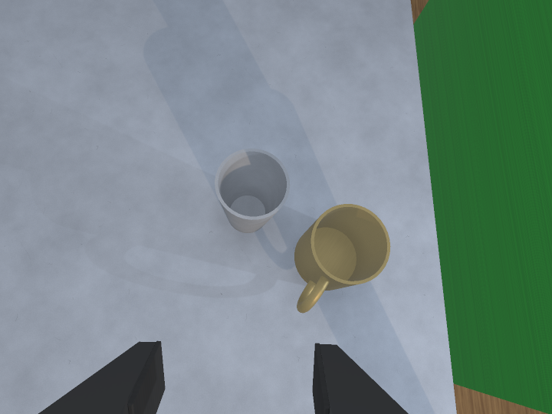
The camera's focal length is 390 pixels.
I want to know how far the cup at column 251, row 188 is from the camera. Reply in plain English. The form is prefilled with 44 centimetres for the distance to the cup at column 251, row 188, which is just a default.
43.8 centimetres.
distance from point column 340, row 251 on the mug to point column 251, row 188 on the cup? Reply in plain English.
12.8 centimetres or so.
